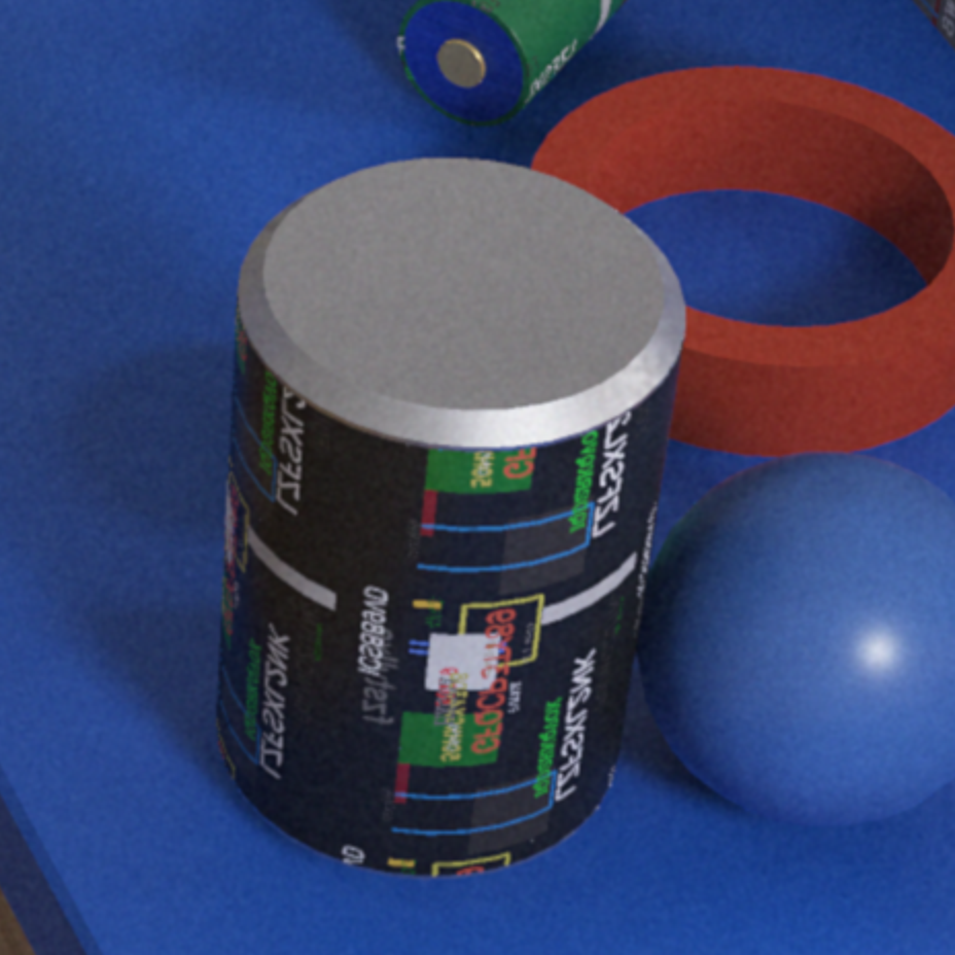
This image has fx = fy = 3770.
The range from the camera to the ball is 25.1 inches.
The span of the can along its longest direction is 5 inches.
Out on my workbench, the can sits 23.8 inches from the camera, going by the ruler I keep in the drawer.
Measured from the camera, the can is 23.8 inches away.
